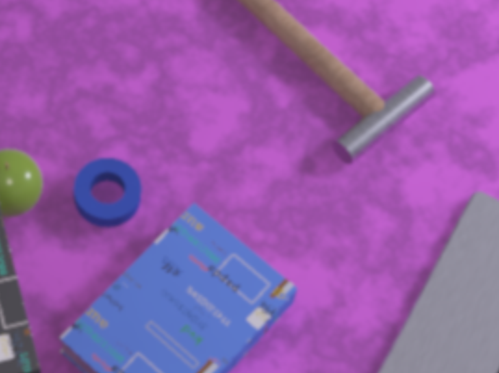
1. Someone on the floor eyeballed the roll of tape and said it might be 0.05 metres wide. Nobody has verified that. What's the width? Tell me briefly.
In reality, the roll of tape is 0.06 metres wide.
